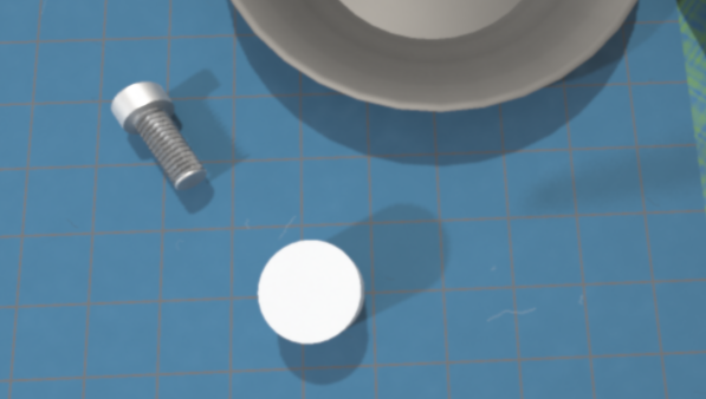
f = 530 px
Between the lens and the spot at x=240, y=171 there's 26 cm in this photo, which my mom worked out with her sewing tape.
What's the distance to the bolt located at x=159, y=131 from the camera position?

24.7 cm

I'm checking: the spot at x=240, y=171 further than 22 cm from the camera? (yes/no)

yes

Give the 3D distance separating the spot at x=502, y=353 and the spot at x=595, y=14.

16.1 cm

